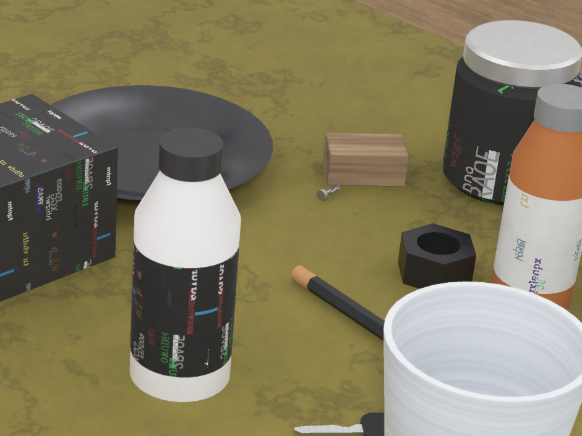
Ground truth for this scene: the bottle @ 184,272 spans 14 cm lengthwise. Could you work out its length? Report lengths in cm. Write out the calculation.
True size = 14.0 cm, as given
So the length is 14.0 cm.
